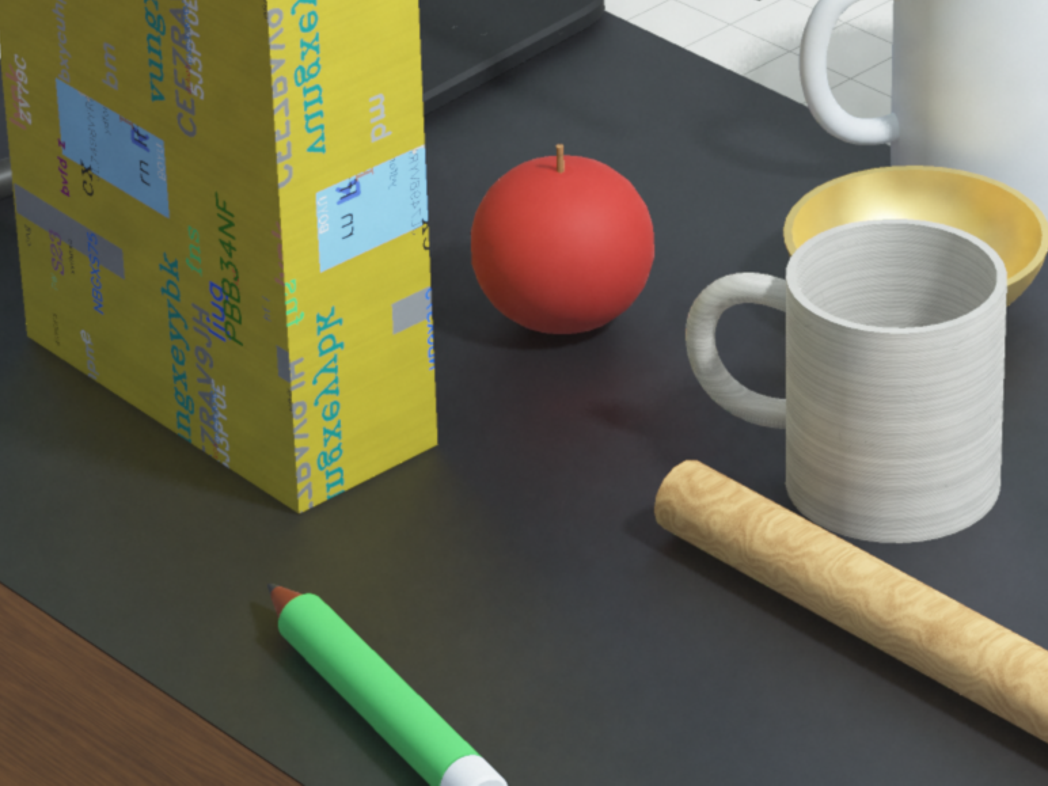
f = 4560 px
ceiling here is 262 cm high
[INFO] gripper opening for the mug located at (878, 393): 11 cm
